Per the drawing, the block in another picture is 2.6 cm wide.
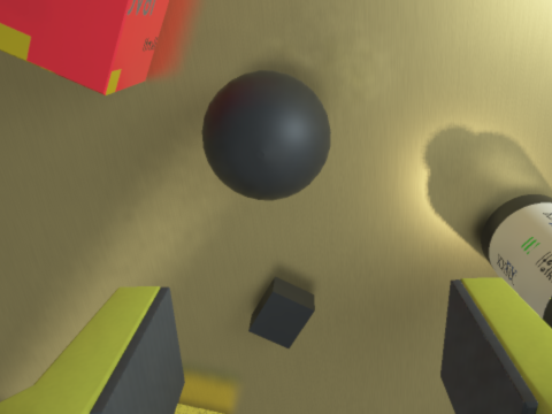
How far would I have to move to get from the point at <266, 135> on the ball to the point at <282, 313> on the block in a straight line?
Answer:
About 14 cm apart.
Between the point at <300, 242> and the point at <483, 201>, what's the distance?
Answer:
Around 12 cm.
